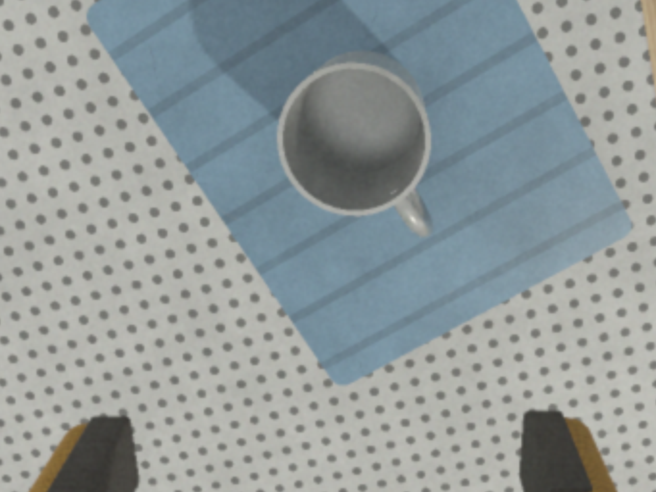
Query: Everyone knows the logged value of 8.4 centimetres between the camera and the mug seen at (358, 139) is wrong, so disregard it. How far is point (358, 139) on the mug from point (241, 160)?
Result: 8.1 centimetres.
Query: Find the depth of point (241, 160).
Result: 53.2 centimetres.
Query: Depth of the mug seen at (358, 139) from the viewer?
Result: 51.6 centimetres.
